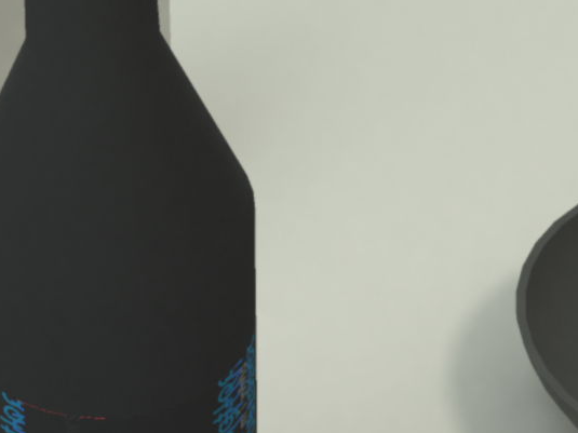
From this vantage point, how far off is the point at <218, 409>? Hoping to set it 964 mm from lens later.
703 mm
